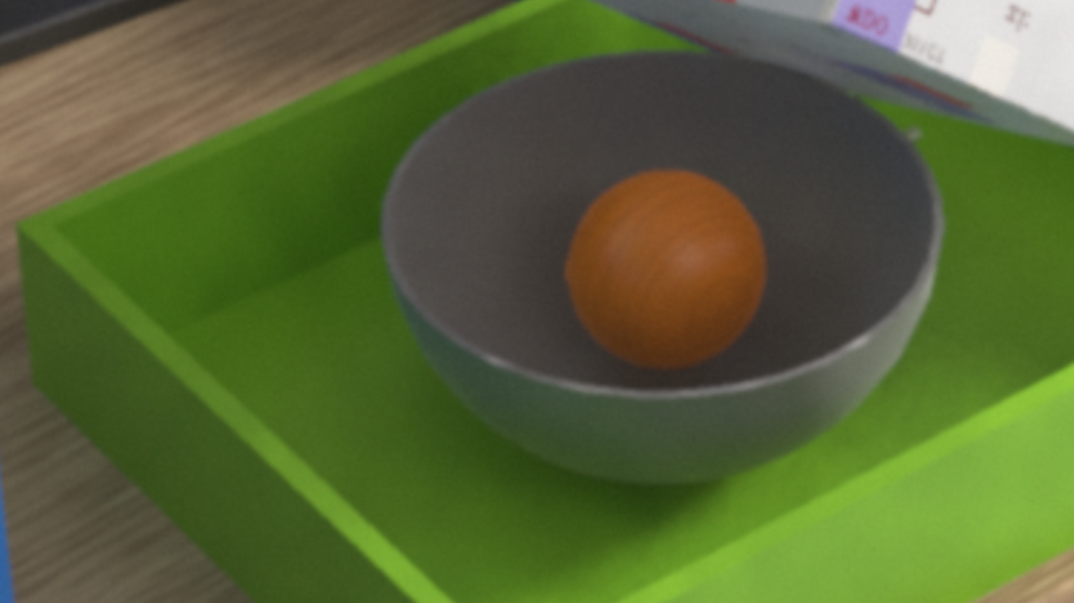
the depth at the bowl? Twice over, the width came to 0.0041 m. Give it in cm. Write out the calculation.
0.0041 m can't be right, so I'll go by the picture.
True size ≈ 19.4 cm
Edges: (389, 267), (934, 267)
Apparent size = 934 - 389 = 545 px
Focal length ≈ 4830 px
Depth = focal length * true size / apparent size = 4830 * 19.4 / 545 = 171.9 cm
